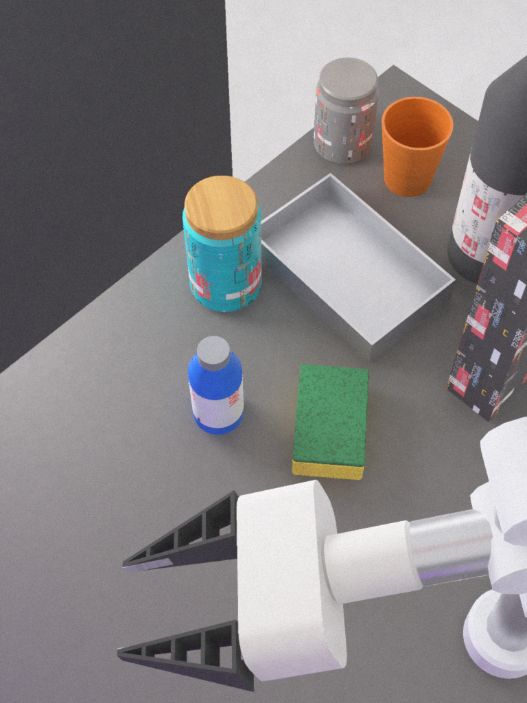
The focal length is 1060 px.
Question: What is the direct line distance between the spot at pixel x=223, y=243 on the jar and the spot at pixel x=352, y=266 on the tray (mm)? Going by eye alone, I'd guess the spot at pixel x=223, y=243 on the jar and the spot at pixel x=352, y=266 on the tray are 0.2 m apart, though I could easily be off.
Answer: 191

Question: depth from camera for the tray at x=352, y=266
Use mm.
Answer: 1165

